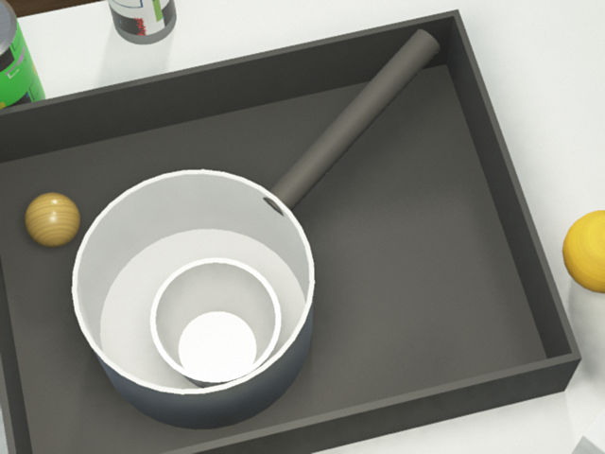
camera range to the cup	100 centimetres
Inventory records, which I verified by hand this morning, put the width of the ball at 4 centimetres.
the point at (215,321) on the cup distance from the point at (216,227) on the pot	8 centimetres
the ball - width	4 centimetres
